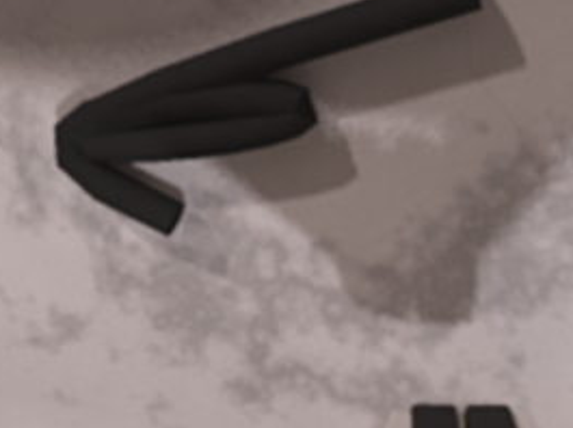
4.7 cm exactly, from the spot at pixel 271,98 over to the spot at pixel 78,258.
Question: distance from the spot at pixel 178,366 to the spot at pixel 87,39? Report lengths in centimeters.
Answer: ~5.6 cm

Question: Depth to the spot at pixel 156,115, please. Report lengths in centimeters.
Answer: ~13.2 cm

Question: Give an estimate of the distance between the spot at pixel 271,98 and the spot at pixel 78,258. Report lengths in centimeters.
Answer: 4.7 cm

